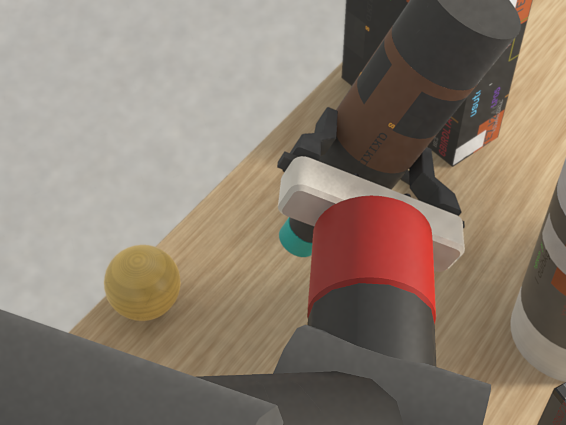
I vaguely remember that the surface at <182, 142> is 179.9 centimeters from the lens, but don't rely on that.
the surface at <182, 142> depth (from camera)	186 centimeters
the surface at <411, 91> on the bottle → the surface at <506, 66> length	24.8 centimeters
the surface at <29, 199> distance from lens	176.6 centimeters
